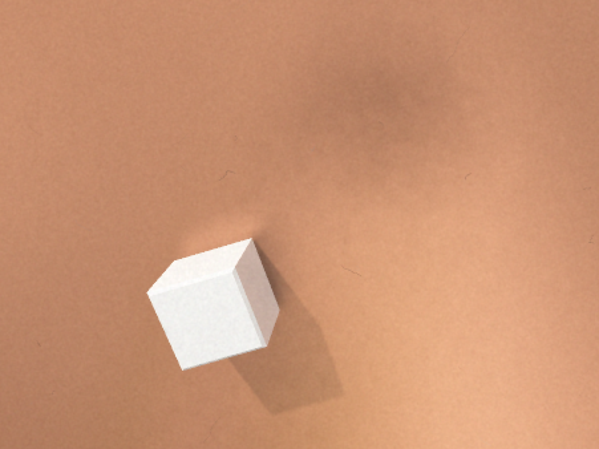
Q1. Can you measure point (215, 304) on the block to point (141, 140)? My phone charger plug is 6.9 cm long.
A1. about 7.1 cm

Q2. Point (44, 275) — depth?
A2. about 26.9 cm

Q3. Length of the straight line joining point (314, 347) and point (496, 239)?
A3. about 9 cm

